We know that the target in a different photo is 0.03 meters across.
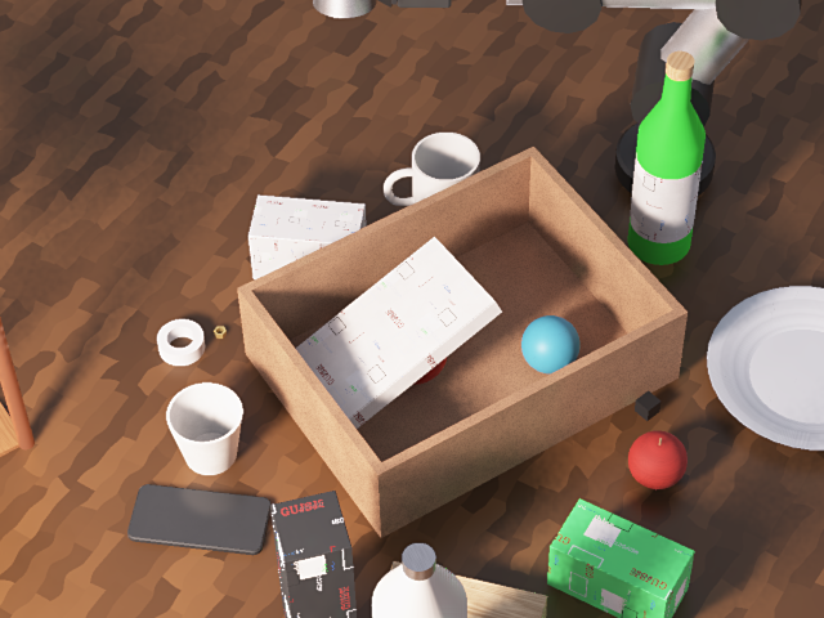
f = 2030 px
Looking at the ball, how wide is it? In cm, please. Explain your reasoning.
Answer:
Distance ≈ 229.0 cm
Endpoints: (524, 356), (575, 329)
Span in pixels = √((575 − 524)² + (356 − 329)²) = 58 px
True span = distance × span in pixels / focal length = 229.0 × 58 / 2030 = 6.5 cm
